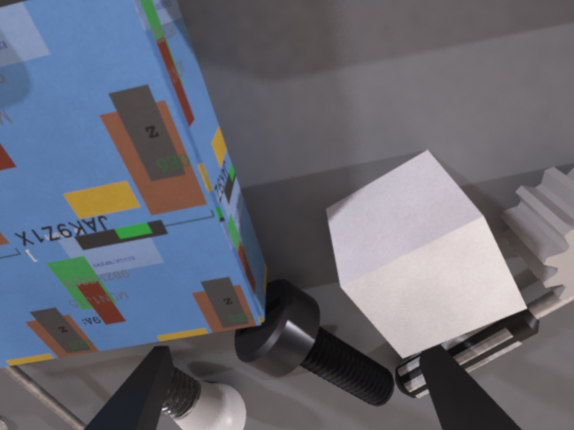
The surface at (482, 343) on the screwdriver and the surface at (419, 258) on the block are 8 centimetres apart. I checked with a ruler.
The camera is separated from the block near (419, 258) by 8 centimetres.
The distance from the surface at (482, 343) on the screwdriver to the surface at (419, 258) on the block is 8 centimetres.
